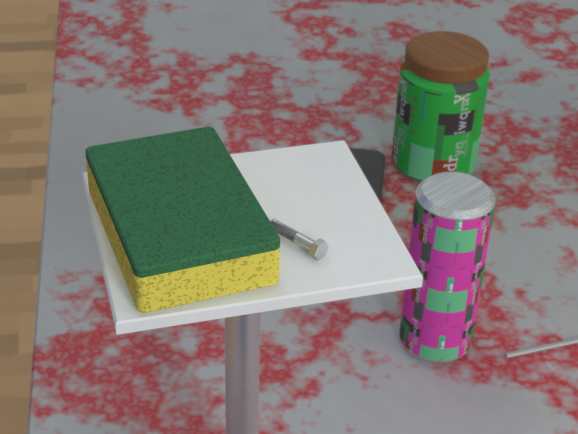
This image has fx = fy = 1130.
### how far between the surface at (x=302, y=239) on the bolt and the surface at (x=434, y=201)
205 mm

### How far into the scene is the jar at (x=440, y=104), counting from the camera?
942 mm

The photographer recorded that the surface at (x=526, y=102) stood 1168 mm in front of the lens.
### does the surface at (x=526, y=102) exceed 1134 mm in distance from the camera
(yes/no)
Yes

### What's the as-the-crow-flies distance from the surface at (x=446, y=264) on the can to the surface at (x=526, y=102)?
429 mm

